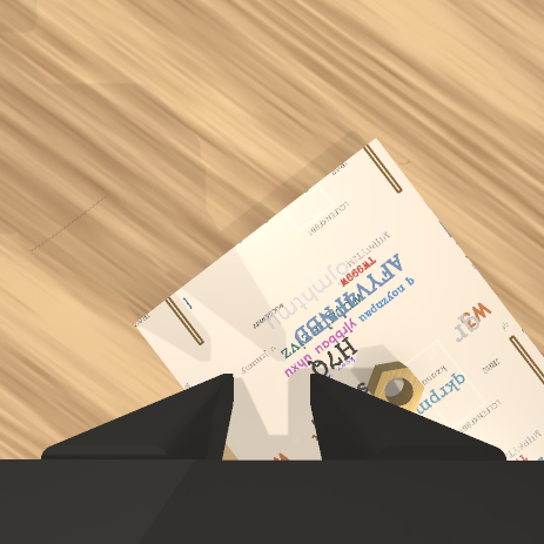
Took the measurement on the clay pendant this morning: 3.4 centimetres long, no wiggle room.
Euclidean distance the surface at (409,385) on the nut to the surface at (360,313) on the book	3.8 centimetres
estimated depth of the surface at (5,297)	15.9 centimetres
